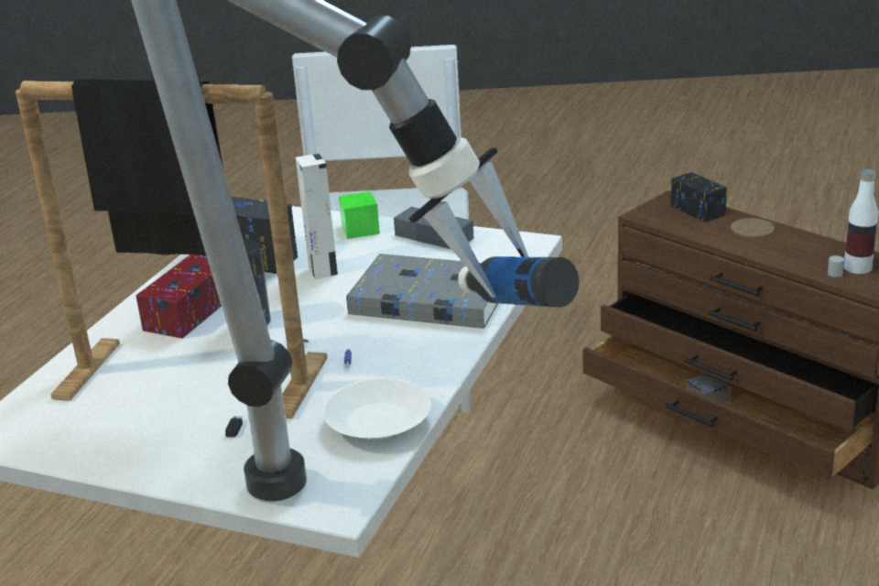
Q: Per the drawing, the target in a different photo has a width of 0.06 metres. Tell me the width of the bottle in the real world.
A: 0.05 metres
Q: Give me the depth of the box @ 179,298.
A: 1.9 metres
